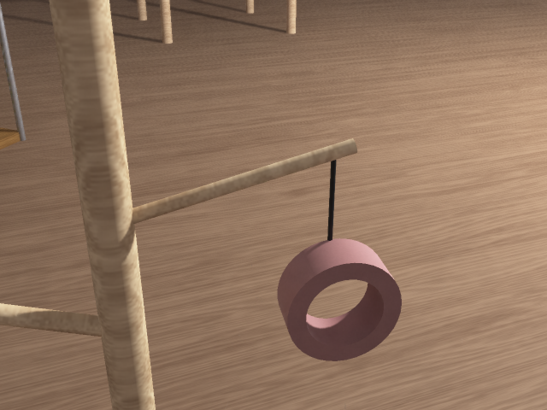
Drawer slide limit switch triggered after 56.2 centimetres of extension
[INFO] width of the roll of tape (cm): 4.5
